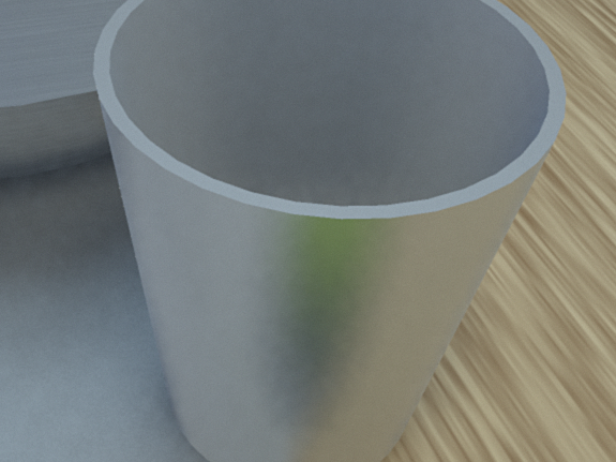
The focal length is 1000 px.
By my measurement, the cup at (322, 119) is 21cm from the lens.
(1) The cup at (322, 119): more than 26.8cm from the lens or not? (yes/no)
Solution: no
